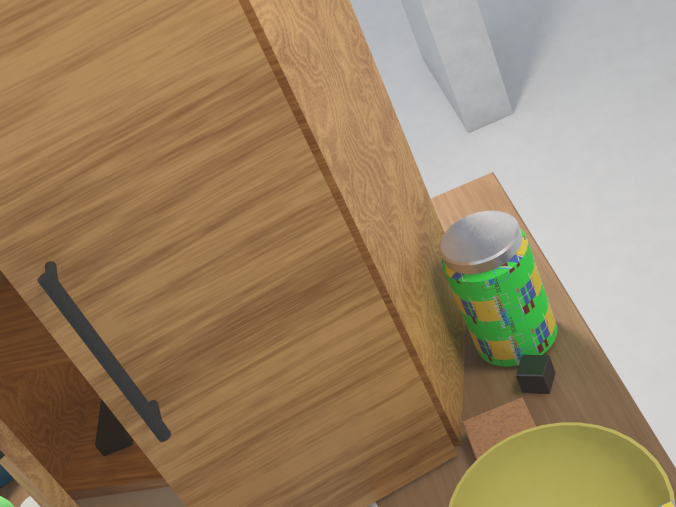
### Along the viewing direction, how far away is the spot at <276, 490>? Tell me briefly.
It's 811 mm away.

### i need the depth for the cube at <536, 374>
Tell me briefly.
Close to 869 mm.

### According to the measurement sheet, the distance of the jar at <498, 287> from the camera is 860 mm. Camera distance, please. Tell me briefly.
It's 860 mm away.

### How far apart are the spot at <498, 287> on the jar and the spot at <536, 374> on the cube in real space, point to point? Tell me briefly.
91 mm

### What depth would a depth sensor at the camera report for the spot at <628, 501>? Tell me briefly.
750 mm.

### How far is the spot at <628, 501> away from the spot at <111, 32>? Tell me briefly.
I get 534 mm.

